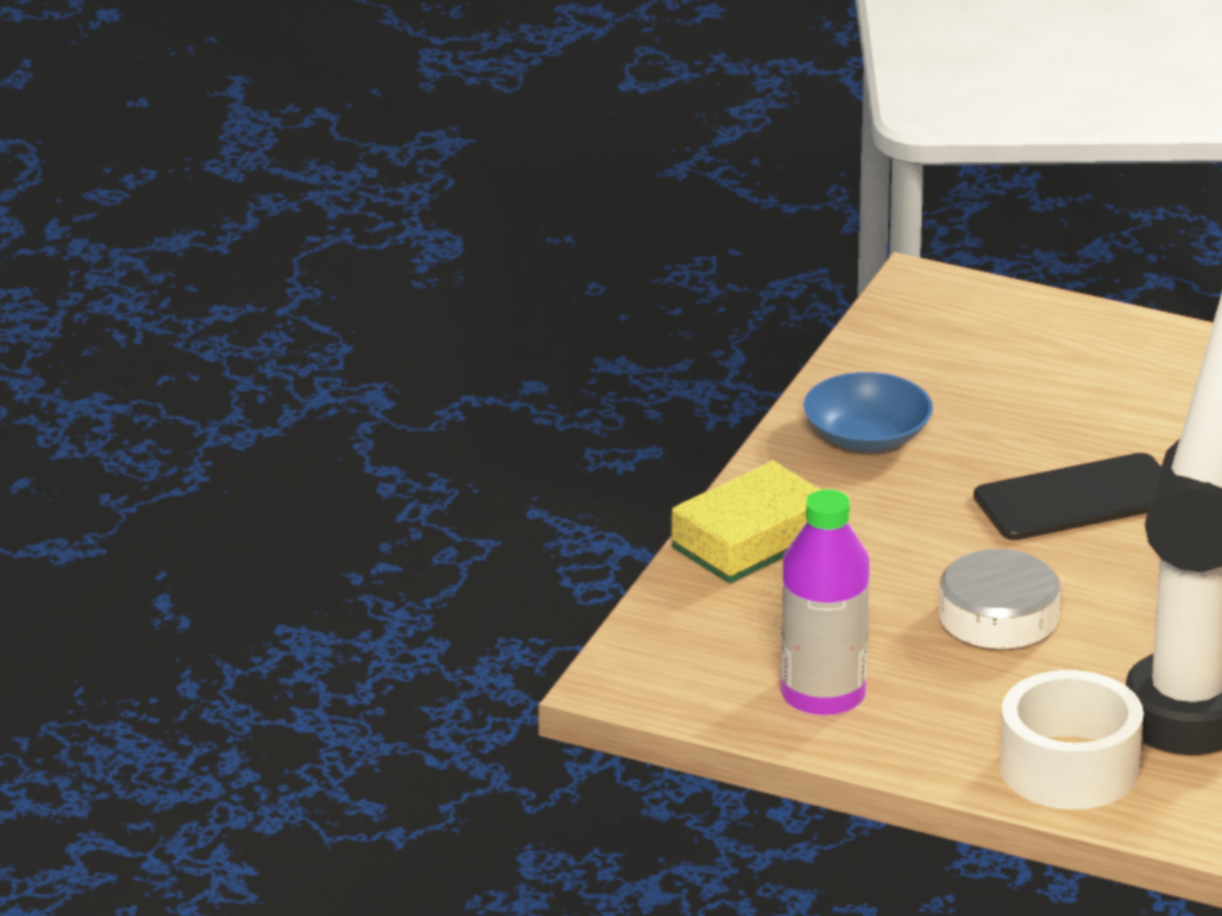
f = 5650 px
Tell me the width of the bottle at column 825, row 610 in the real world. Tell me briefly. It measures about 0.06 metres.
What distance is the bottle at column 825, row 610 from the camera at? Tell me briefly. Its depth is about 3.85 metres.
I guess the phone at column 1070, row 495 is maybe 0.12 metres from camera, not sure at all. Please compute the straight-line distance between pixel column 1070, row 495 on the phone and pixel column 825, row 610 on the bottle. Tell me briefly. roughly 0.33 metres
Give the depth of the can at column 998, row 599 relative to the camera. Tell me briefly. That's 3.96 metres.
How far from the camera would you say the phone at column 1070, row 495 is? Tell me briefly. Somewhere near 4.12 metres.
